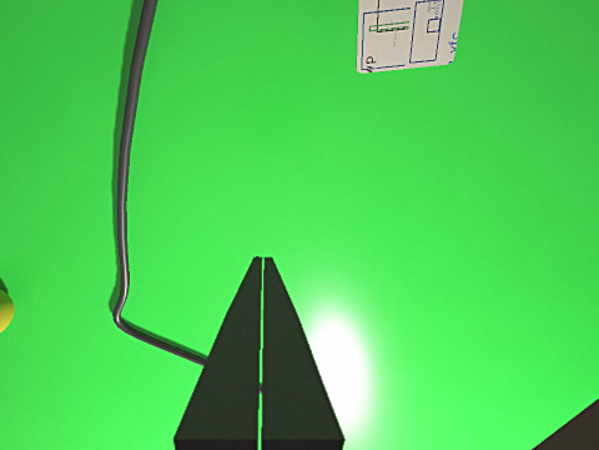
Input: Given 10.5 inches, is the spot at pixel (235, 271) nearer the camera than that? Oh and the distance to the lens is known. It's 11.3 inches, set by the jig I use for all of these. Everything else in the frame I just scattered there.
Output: no
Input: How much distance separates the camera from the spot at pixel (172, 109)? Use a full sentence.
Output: Relative to the camera, the spot at pixel (172, 109) sits at a depth of 8.5 inches.
